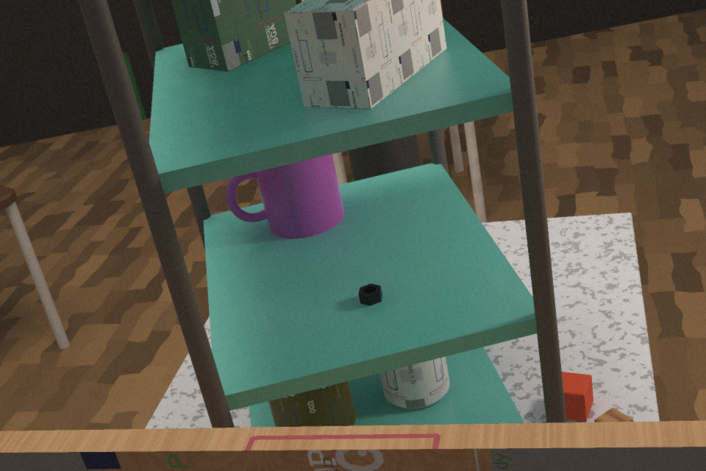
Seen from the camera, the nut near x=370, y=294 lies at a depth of 84 cm.
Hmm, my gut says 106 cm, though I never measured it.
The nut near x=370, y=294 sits 84 cm from the camera.
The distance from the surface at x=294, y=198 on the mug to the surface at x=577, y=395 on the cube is 35 cm.
